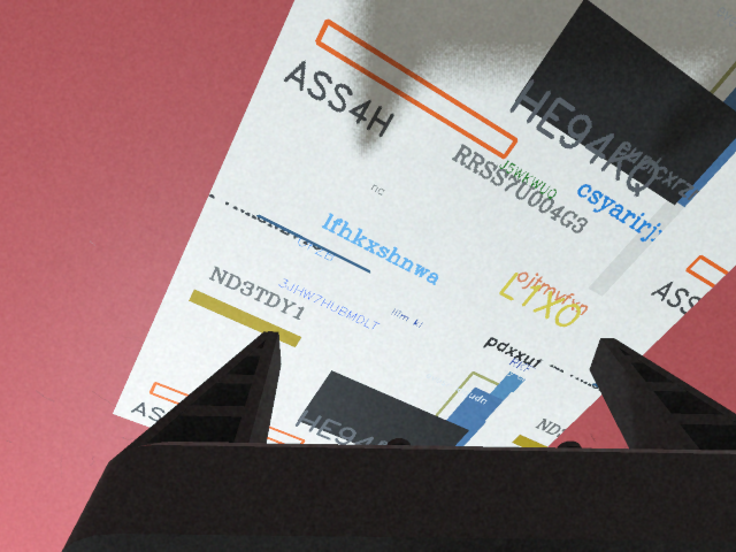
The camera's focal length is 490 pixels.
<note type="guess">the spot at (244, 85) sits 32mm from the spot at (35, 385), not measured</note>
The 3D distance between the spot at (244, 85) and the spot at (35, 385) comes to 182mm.
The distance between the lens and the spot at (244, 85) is 175mm.
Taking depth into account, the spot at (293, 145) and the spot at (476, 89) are 70mm apart.
